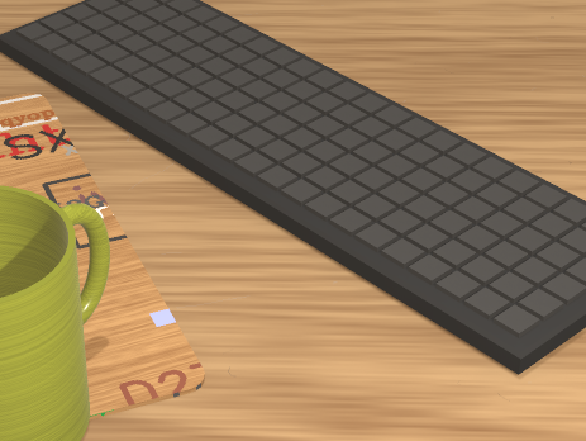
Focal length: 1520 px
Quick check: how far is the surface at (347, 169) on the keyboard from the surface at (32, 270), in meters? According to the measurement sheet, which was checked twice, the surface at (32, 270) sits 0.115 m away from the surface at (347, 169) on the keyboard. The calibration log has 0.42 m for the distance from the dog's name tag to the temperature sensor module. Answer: 0.115
